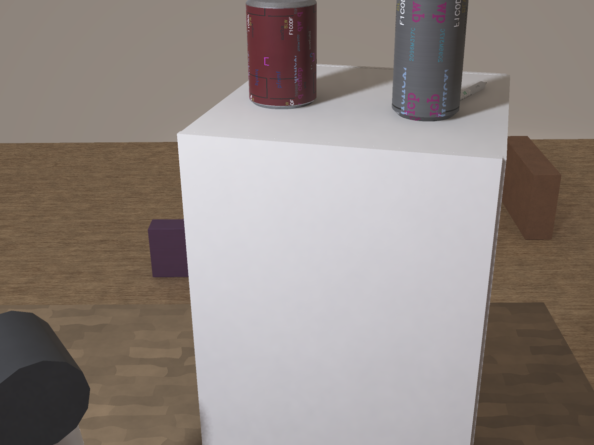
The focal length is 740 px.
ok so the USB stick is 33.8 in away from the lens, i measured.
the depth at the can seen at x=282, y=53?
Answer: About 30 in.
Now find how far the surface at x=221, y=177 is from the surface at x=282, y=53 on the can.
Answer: It comes to 5.8 in.
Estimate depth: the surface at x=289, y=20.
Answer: I'd say 29.5 in.
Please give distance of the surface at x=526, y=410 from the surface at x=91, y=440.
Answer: About 26.8 in.
